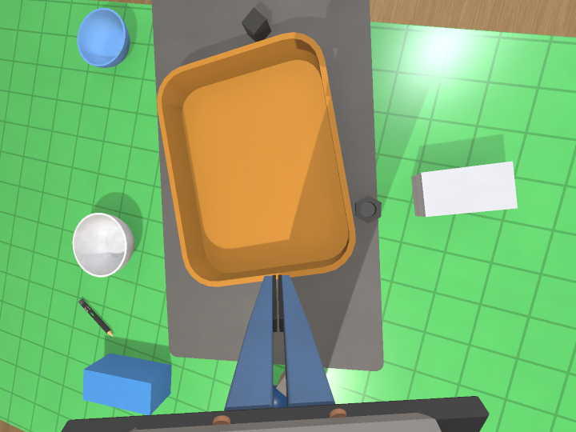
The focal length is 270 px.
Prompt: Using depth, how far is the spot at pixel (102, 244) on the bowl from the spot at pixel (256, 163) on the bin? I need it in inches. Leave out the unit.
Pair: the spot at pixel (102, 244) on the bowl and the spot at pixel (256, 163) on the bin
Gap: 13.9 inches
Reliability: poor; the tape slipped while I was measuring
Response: 11.6

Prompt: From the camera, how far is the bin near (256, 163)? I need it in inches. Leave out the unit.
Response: 15.5

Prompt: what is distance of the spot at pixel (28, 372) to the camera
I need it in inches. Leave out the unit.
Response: 19.4

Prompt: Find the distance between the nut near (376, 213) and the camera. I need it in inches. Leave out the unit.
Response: 13.7

